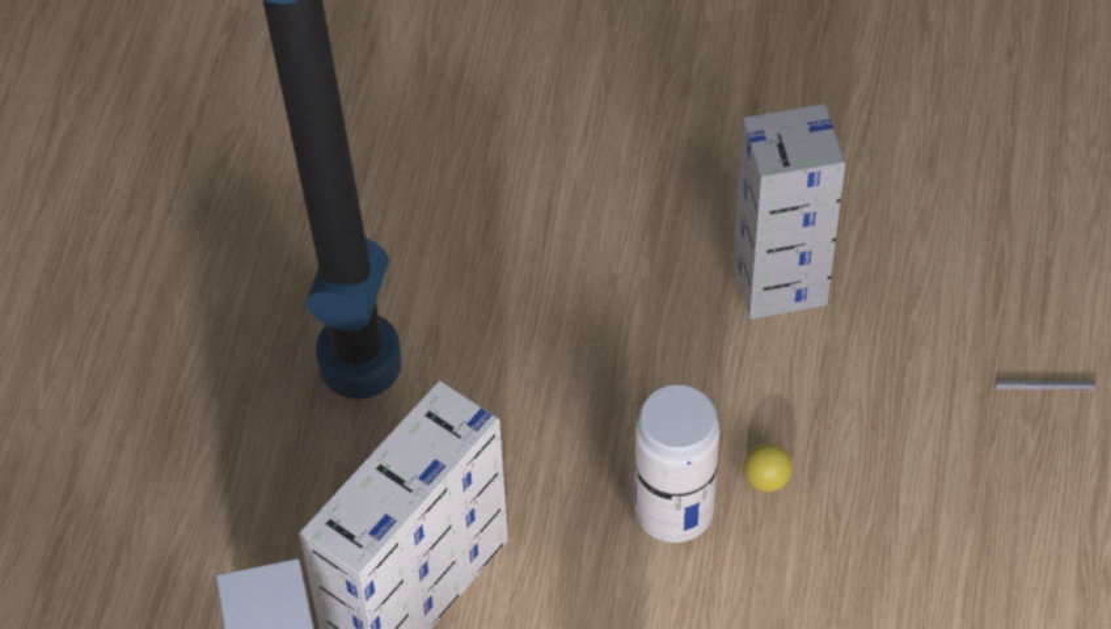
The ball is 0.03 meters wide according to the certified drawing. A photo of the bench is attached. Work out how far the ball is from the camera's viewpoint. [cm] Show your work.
Physical size = 3.0 cm, as given
Edge pixels: (744, 467), (791, 467)
Size in the image = 791 − 744 = 47 px
Focal length ≈ 2600 px
Distance from the camera = focal length × physical size ÷ size in the image = 2600 × 3.0 ÷ 47 = 166.0 cm
